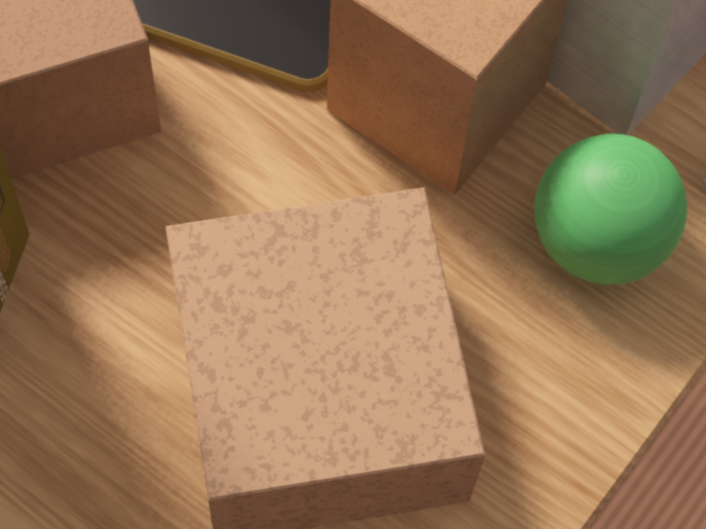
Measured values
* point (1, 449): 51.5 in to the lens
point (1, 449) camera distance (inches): 51.5
